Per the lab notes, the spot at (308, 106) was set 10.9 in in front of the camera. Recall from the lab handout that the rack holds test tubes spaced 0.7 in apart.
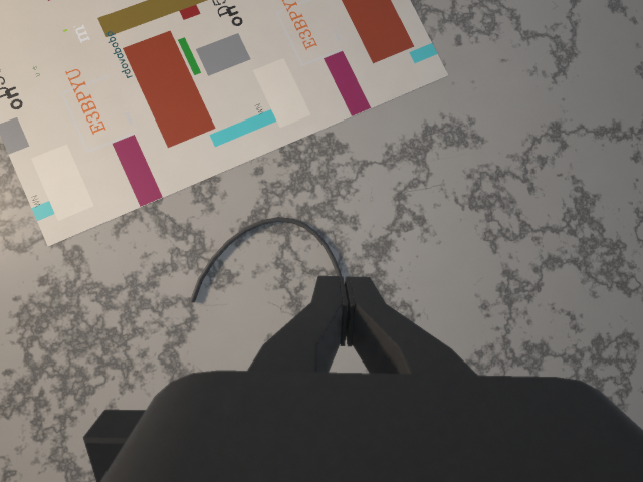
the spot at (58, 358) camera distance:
9.6 in
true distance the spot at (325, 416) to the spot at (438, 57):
13.2 in
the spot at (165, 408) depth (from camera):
1.8 in
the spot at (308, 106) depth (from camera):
10.9 in
